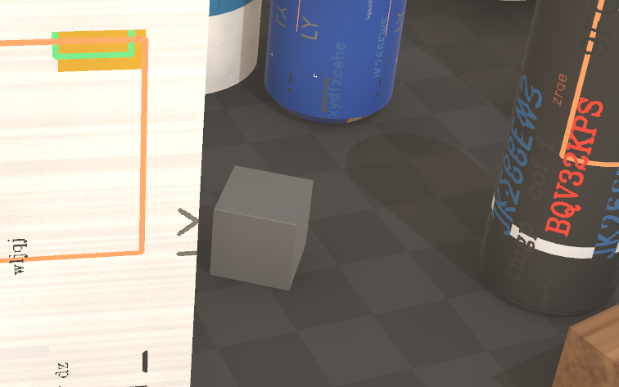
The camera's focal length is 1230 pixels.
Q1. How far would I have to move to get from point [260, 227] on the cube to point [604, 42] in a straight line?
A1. About 0.135 m apart.

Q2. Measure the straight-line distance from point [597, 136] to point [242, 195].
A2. Roughly 0.128 m.

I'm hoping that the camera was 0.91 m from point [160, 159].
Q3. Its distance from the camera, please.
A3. Looks like 0.259 m.

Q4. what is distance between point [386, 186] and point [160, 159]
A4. It's about 0.275 m.

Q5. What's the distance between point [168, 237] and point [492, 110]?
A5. Estimated: 0.342 m.

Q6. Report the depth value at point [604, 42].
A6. Roughly 0.4 m from the viewpoint.

